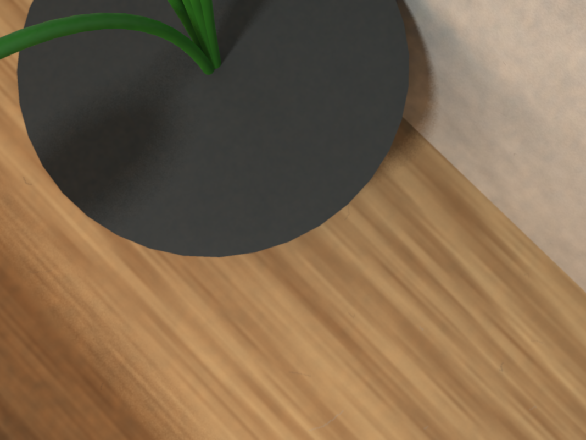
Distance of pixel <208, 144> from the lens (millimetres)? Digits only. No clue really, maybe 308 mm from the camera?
298
